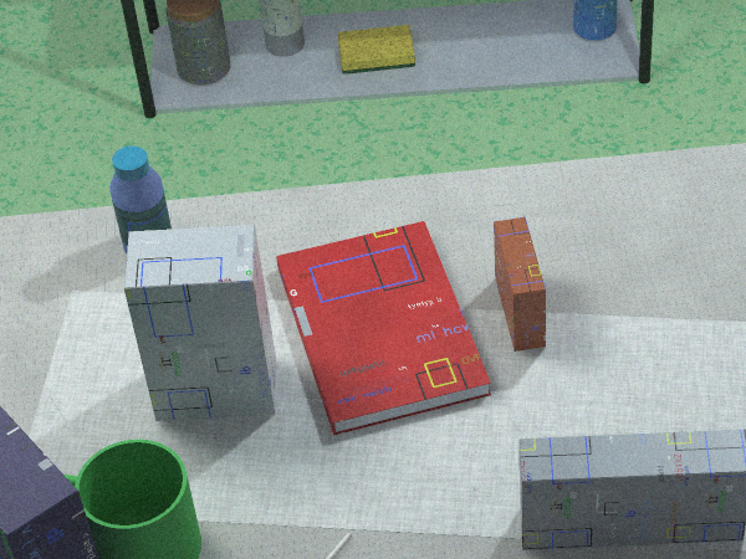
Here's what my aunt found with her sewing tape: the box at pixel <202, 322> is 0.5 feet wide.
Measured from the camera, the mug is 7 feet away.
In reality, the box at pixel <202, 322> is 0.5 feet wide.
